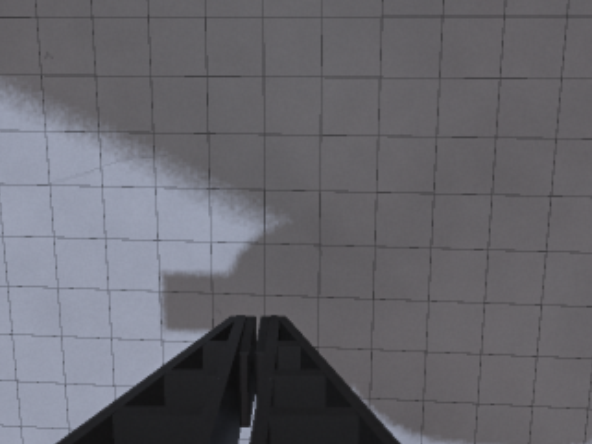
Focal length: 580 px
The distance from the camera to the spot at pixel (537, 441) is 17 centimetres.
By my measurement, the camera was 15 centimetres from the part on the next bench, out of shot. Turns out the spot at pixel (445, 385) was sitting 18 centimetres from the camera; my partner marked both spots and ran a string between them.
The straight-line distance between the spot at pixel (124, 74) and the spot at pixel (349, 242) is 8 centimetres.
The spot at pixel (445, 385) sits 18 centimetres from the camera.
